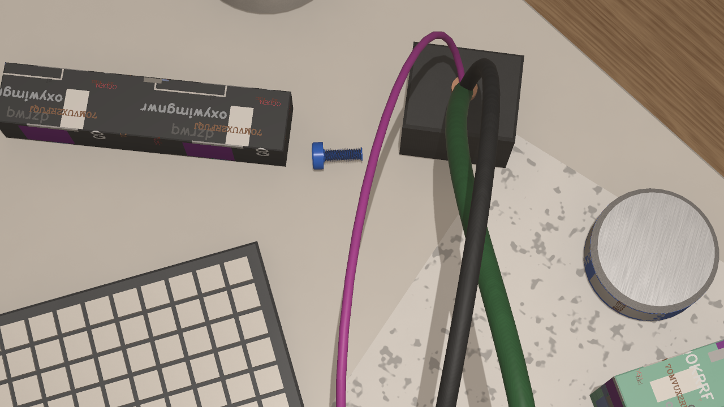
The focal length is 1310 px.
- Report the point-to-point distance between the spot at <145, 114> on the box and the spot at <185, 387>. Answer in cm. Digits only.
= 18.5
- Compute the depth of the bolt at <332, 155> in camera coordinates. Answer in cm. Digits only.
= 89.7
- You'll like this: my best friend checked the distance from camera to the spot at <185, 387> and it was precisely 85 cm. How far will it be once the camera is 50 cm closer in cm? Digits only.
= 35
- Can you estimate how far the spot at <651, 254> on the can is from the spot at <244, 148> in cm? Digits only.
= 27.9
